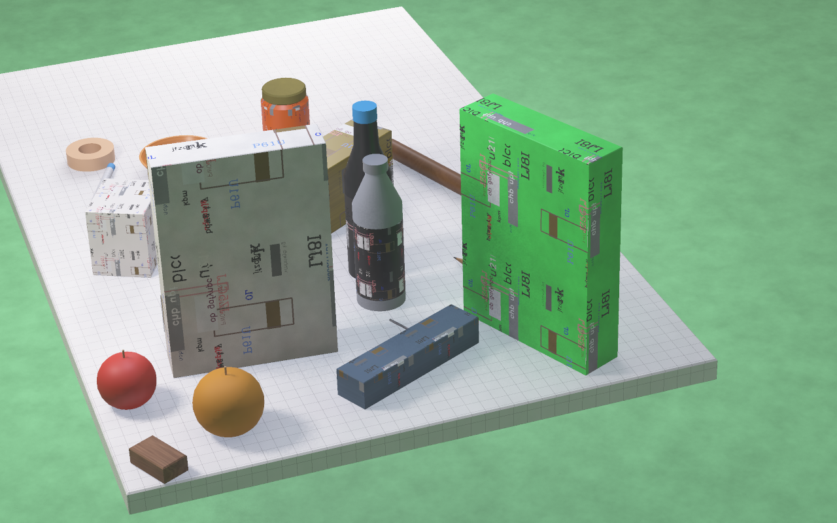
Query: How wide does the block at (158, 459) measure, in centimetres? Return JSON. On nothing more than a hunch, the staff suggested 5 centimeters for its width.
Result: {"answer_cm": 4}
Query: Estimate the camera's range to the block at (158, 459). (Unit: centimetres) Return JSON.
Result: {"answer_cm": 222}
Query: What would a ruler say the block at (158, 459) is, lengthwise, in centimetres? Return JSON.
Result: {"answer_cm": 6}
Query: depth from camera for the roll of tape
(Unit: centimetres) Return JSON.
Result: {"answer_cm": 286}
